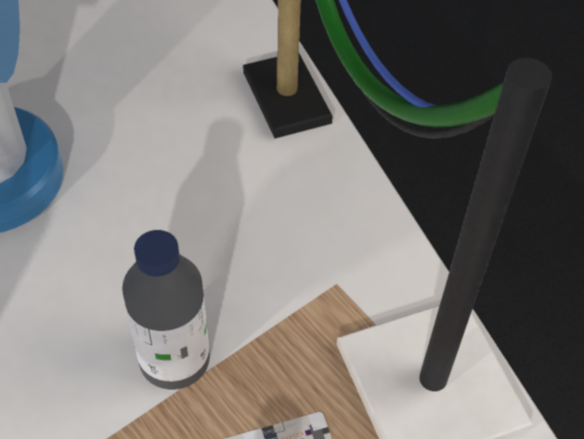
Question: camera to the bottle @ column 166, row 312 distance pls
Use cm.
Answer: 66

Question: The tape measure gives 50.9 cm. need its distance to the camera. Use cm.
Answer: 50.9

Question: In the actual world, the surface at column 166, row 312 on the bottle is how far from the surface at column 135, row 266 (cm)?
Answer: 3

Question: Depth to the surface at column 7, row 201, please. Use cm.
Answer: 62.7

